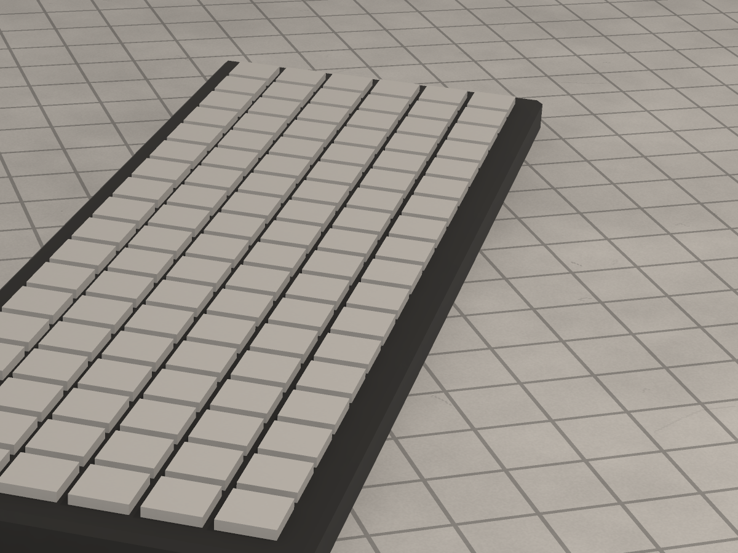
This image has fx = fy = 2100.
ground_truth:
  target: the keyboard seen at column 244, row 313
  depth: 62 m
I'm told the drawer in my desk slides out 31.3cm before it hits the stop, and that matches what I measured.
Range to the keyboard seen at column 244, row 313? About 62.2cm, going by the photo. Is 62 m a typo?
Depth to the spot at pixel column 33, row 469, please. 53.1cm.
